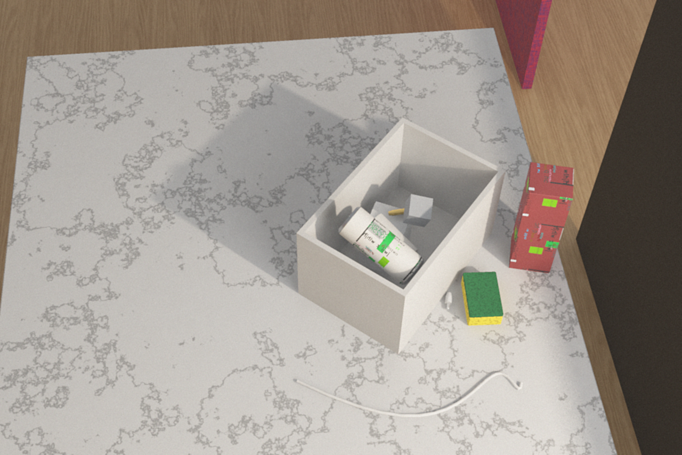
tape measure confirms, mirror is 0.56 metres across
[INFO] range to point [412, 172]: 1.8 metres
